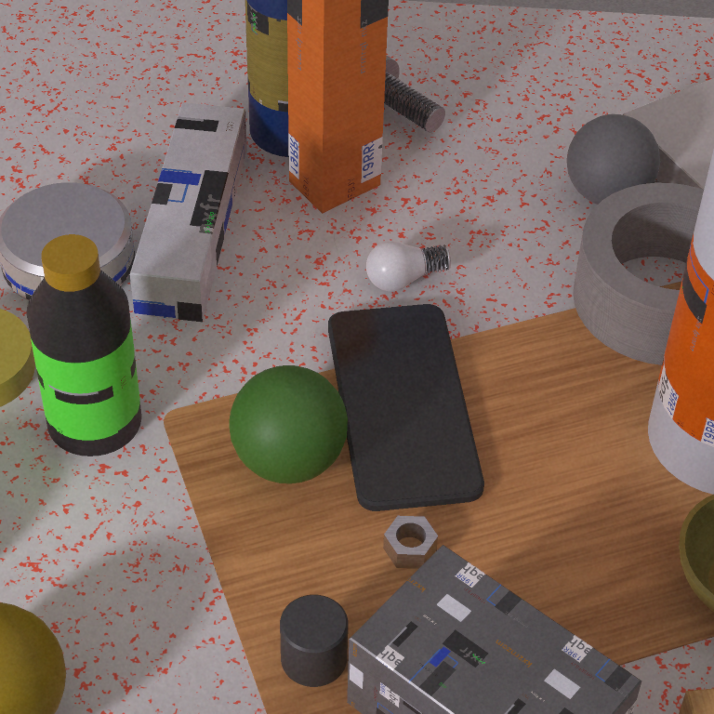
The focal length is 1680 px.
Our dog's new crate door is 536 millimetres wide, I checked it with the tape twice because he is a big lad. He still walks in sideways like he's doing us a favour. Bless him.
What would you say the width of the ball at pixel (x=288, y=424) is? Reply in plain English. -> roughly 65 millimetres
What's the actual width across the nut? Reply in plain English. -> Probably around 29 millimetres.
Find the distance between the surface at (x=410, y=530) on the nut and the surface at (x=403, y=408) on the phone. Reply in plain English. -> approx 86 millimetres
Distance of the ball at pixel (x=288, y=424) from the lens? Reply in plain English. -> 913 millimetres or so.
